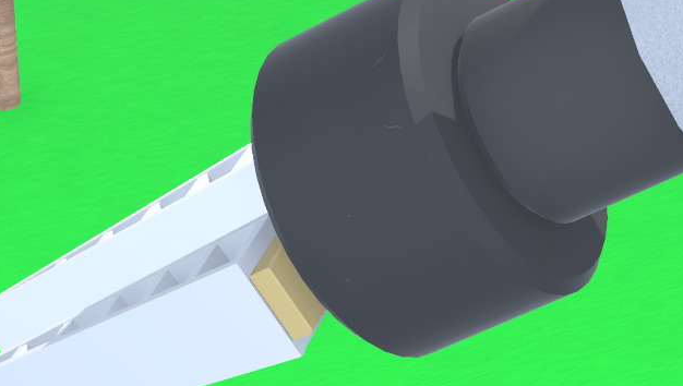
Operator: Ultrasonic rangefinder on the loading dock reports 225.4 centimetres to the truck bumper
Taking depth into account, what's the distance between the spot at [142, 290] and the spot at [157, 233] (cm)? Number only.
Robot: 5.2
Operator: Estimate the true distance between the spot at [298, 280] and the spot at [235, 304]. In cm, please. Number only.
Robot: 1.5
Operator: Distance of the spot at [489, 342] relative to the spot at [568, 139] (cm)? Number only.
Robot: 152.3
